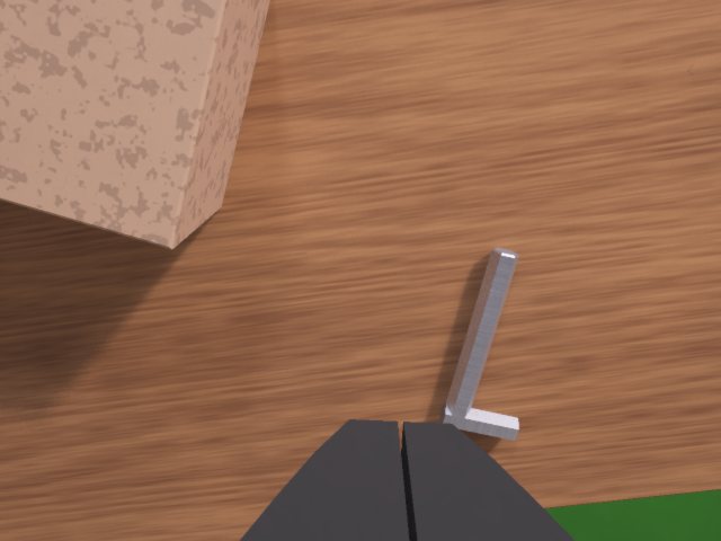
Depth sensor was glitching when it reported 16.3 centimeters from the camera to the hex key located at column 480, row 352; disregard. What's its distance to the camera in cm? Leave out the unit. 21.3
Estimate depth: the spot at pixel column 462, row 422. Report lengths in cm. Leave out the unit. 22.1
